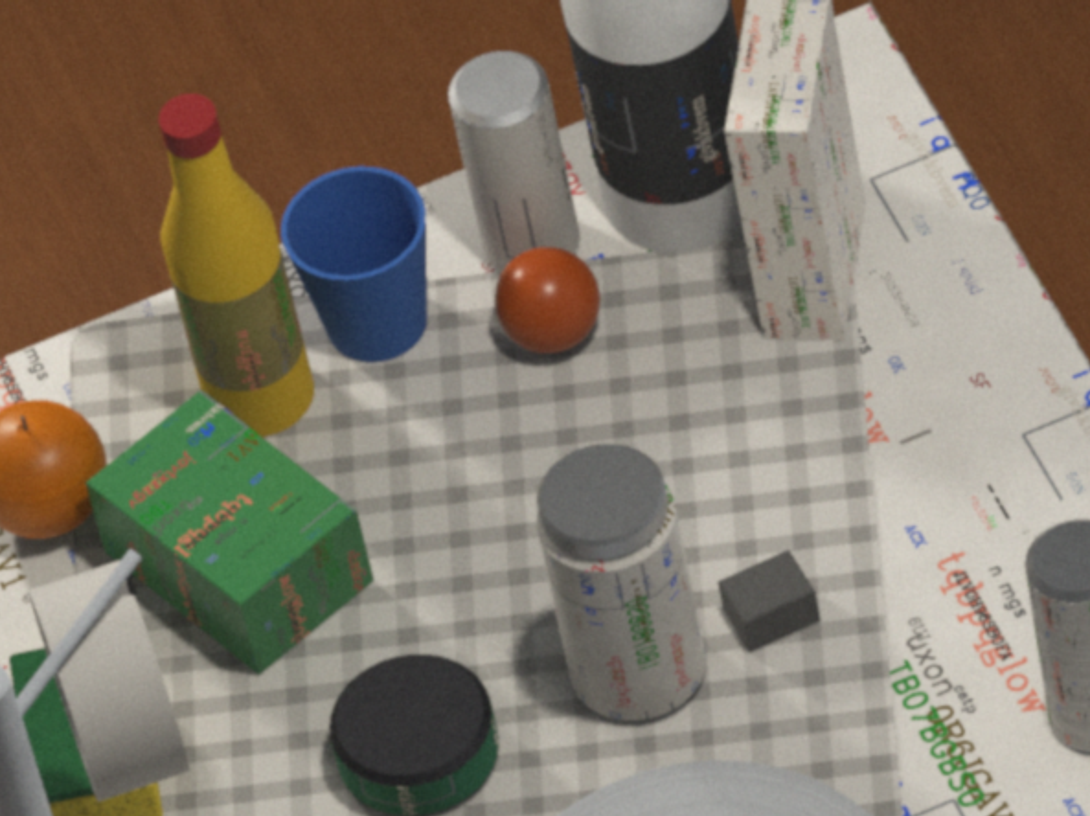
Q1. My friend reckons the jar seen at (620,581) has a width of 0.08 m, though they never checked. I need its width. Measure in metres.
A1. roughly 0.07 m

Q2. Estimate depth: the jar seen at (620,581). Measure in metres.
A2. roughly 4.54 m

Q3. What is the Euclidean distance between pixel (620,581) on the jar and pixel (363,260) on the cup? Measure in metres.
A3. roughly 0.36 m

